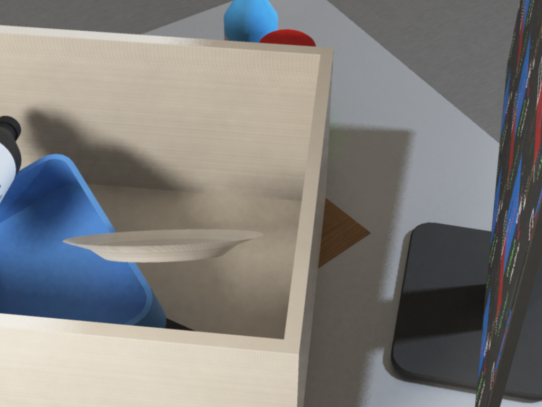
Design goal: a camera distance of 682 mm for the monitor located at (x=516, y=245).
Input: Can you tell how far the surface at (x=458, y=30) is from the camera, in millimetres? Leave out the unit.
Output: 2699
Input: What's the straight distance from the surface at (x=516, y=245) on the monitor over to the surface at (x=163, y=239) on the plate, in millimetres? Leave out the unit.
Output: 414
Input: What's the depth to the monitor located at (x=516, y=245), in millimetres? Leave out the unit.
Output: 748
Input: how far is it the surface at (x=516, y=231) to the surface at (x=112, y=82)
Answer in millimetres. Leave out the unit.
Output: 545
